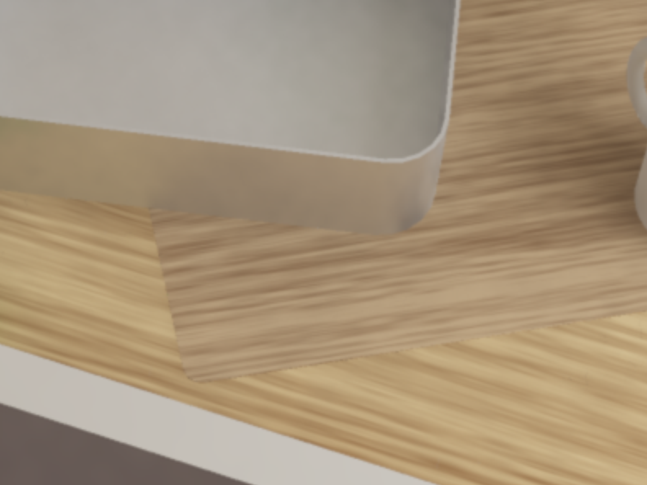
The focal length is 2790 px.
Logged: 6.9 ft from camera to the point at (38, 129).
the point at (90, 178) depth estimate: 7.1 ft
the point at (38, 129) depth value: 6.9 ft
